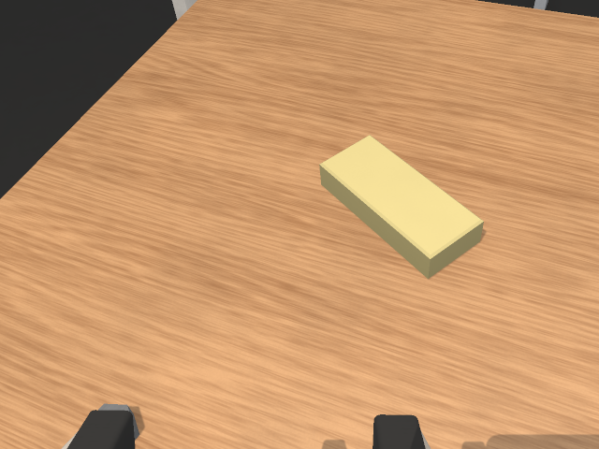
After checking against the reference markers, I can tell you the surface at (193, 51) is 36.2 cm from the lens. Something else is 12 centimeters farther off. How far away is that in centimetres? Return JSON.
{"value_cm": 48.2}
